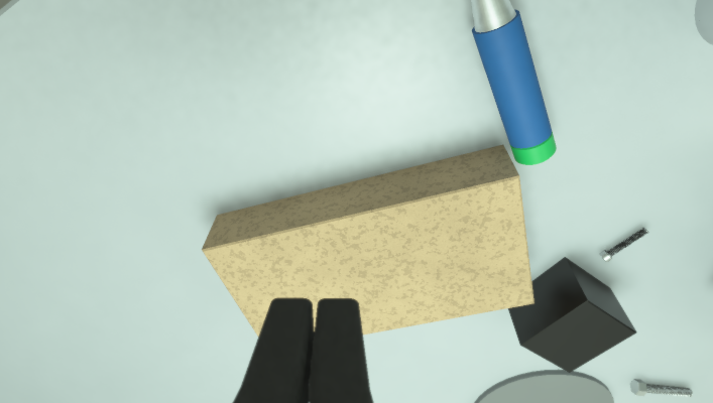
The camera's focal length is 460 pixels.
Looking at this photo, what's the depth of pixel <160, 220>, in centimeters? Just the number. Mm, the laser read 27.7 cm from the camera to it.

27.7

